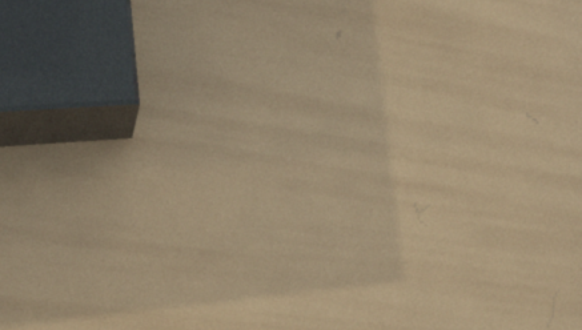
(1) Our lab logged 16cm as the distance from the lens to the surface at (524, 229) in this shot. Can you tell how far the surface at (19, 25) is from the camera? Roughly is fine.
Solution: About 11cm
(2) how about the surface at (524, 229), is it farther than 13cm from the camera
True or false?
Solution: True
